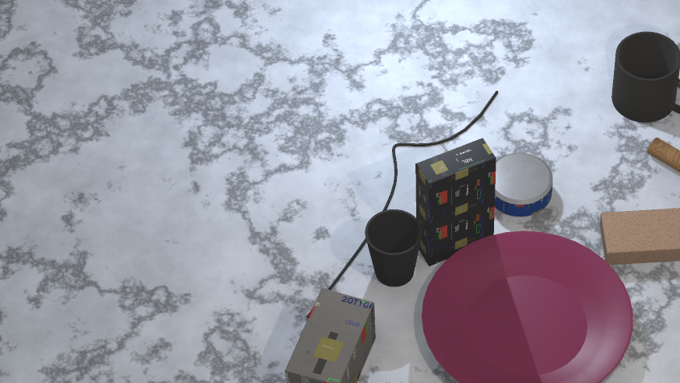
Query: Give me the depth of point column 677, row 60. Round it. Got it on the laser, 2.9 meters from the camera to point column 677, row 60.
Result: 2.9 meters
